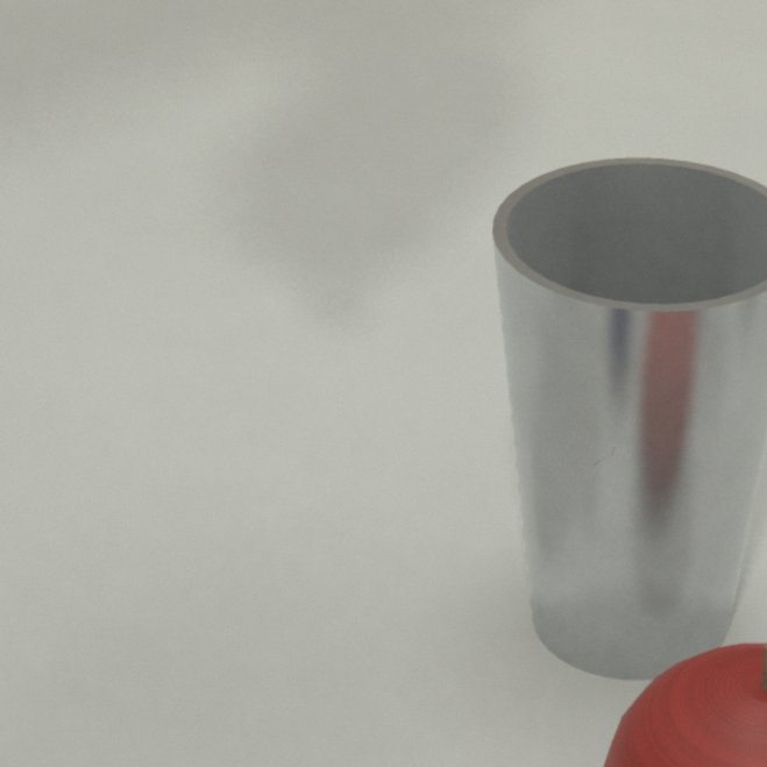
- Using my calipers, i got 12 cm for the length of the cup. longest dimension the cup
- 12 cm
